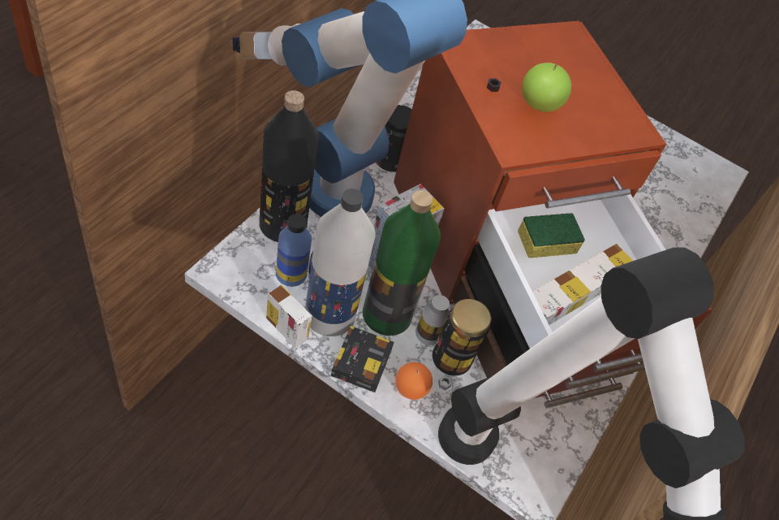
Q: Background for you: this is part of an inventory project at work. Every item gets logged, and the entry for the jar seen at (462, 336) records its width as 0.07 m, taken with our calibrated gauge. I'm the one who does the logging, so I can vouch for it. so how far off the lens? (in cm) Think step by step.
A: Actual span = 7.0 cm (as stated)
Edges: (442, 327), (480, 346)
Span in pixels = √((480 - 442)² + (346 - 327)²) = 42 px
Focal length ≈ 790 px
Distance from the camera = focal length · actual span / span in pixels = 790 · 7.0 / 42 = 131.7 cm
